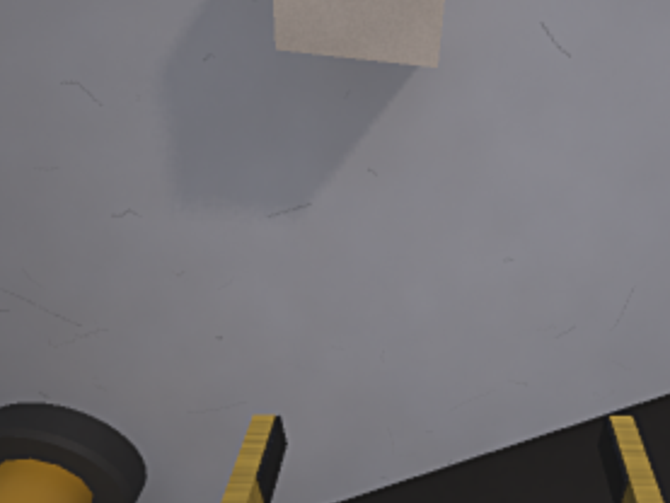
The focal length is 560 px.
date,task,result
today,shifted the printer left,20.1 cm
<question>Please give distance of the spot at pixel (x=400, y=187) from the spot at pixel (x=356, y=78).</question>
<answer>4.4 cm</answer>
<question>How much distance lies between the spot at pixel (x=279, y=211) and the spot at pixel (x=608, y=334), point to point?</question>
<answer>15.7 cm</answer>
